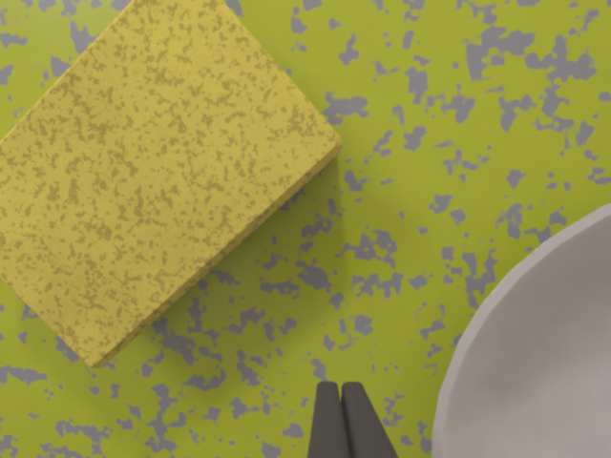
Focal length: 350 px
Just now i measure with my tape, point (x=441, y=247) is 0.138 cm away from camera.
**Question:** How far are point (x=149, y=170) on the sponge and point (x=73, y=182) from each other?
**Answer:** 0.024 meters.

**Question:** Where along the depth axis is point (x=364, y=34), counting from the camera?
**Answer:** 0.129 meters.

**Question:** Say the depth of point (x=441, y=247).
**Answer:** Roughly 0.138 meters. The 0.138 cm figure must have the wrong number or unit.

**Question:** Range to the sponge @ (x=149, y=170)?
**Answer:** 0.105 meters.

